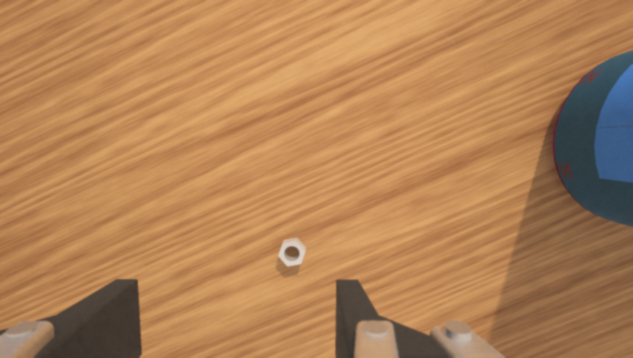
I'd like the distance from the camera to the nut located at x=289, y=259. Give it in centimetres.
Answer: approx. 13.6 cm
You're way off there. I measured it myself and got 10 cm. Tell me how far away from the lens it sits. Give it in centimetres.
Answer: 10 cm
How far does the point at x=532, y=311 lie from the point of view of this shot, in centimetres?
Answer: approx. 10.3 cm
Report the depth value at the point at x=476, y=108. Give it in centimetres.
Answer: approx. 9.7 cm
